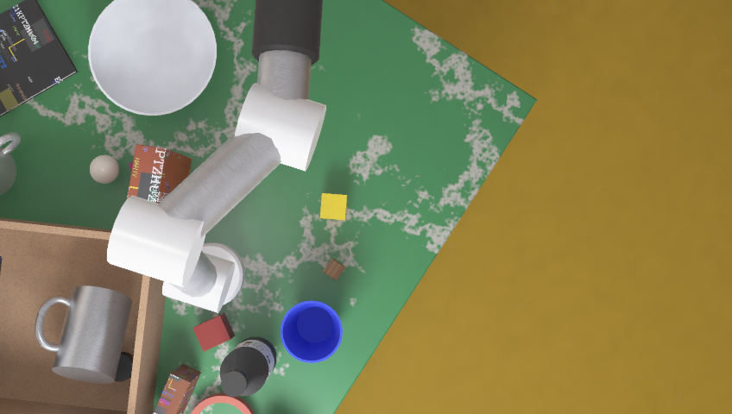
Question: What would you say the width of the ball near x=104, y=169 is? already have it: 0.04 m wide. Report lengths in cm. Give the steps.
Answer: Actual size = 4.0 cm (given)
No estimate is needed, so the answer is 4.0 cm.
